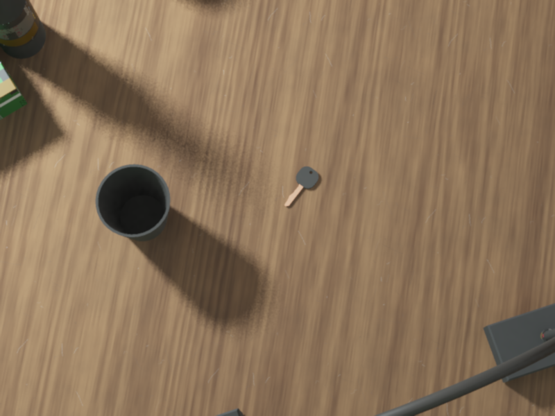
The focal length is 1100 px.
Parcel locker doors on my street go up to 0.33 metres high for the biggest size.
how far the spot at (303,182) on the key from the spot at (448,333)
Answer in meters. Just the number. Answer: 0.25
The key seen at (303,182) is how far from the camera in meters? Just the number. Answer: 1.36
